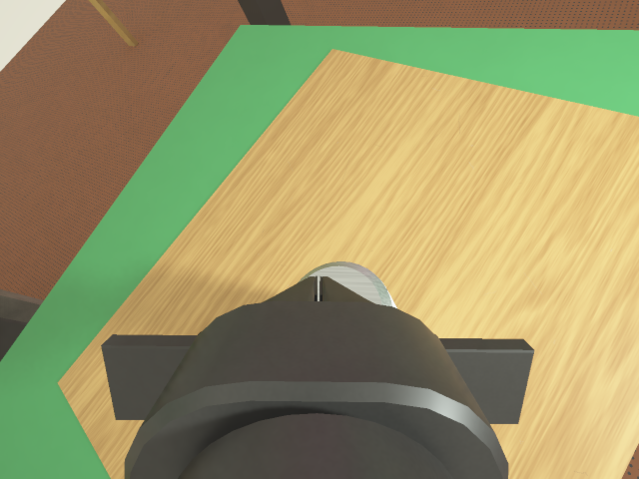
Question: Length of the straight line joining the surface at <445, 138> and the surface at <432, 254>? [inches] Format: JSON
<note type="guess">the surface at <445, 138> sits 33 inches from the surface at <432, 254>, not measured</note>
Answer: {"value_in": 4.9}

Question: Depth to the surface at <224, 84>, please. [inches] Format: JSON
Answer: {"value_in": 19.5}

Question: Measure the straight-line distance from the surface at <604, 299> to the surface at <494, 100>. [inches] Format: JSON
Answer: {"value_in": 8}

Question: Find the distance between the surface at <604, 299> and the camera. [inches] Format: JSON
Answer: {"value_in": 9.3}

